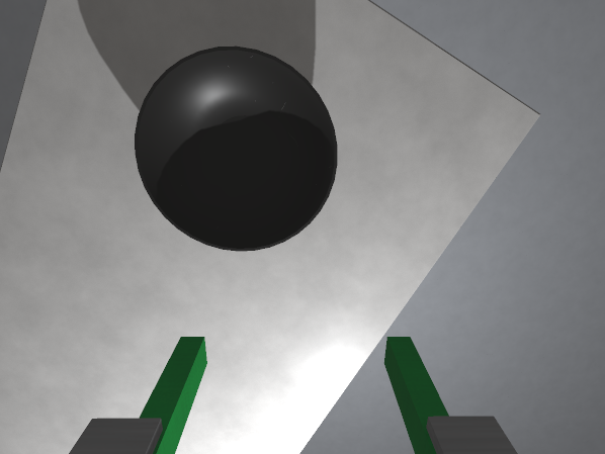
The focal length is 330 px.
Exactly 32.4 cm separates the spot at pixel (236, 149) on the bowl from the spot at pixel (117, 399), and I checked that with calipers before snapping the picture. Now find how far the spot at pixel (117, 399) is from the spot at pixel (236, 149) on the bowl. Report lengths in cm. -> 32.4 cm
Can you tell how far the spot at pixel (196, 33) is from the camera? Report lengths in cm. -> roughly 27.5 cm
